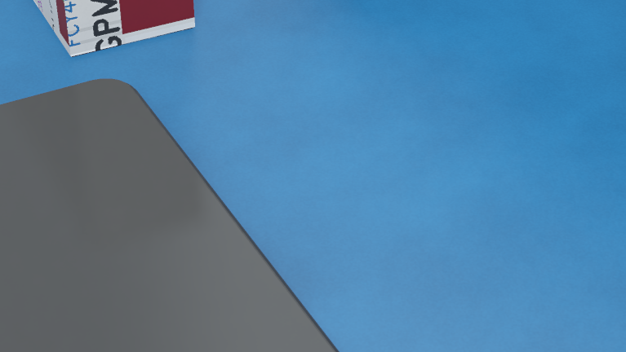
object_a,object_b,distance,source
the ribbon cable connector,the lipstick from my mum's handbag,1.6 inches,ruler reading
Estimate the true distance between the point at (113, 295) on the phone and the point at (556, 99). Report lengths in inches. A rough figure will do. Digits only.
6
